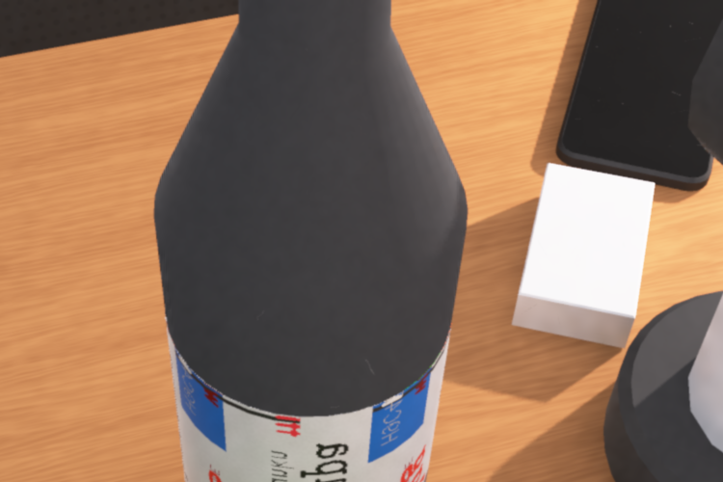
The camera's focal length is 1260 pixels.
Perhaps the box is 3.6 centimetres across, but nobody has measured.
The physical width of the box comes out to 4.6 centimetres.
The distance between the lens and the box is 51.9 centimetres.
